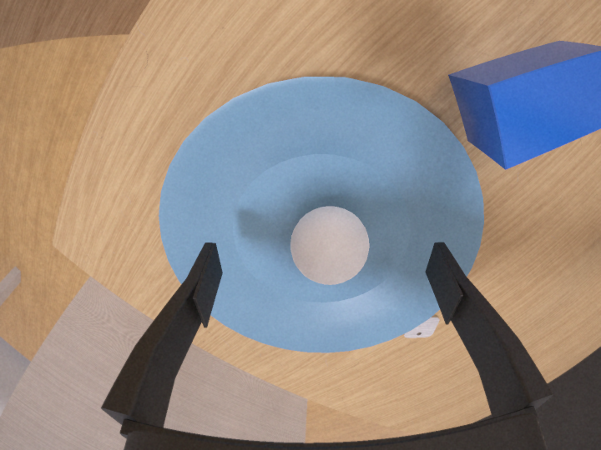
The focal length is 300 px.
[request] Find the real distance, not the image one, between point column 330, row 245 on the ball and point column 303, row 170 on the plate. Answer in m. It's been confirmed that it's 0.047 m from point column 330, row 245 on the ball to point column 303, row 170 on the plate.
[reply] 0.047
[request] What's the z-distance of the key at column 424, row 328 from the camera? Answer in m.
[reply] 0.235
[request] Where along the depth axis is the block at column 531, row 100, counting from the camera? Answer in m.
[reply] 0.096
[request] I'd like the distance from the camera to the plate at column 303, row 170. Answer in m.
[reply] 0.165
